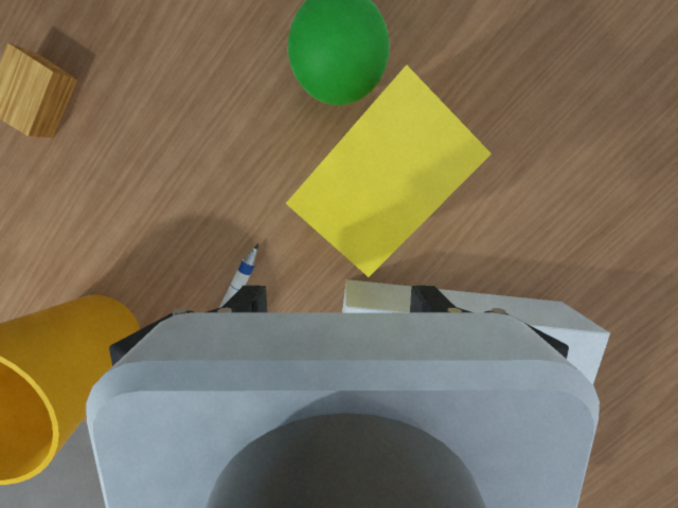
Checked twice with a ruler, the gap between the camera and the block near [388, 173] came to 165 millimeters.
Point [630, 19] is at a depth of 212 millimeters.
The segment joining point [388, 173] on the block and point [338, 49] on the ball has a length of 66 millimeters.
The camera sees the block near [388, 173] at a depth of 165 millimeters.
